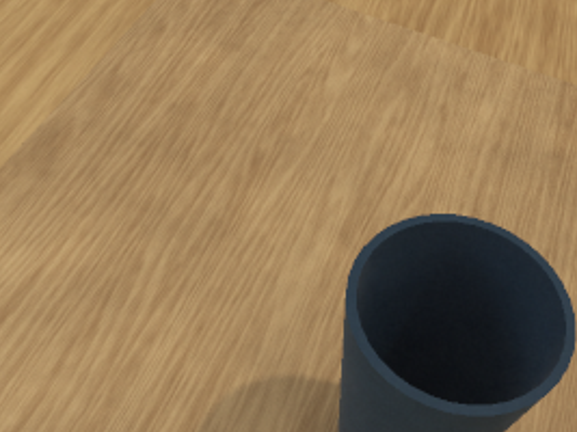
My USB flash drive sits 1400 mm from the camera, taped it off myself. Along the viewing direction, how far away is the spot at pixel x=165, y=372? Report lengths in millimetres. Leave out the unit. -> 298
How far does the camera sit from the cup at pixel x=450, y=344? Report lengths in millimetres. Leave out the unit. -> 257
